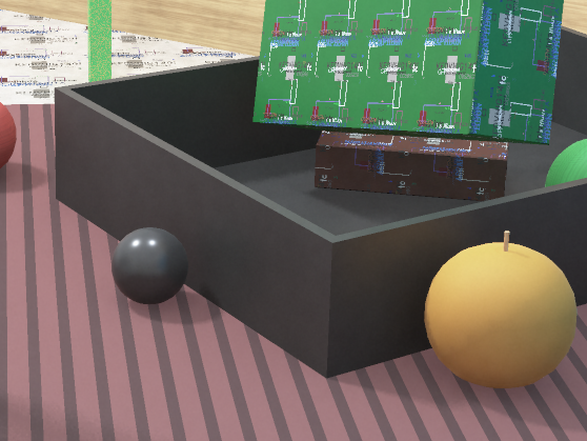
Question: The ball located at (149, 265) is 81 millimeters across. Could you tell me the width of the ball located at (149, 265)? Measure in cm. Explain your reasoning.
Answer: Physical size = 8.1 cm (from the question)
There's nothing to calculate: the width is 8.1 cm.
